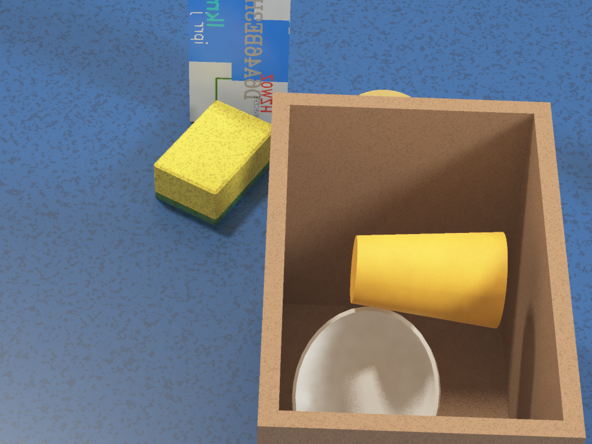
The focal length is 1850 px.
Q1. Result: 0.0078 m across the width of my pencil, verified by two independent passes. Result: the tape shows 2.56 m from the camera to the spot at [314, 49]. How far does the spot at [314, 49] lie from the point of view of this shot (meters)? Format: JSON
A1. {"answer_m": 2.56}

